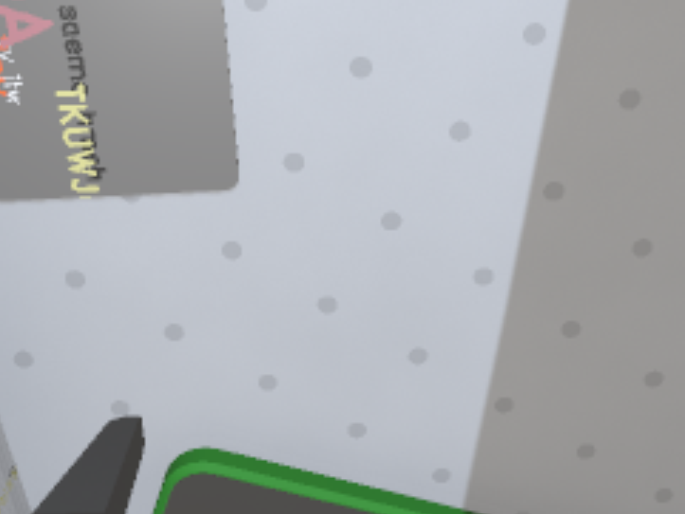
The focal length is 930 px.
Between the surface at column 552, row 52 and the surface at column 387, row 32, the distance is 3.4 cm.
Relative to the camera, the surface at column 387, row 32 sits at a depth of 18.4 cm.
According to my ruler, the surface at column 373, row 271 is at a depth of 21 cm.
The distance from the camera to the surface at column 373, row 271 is 21 cm.
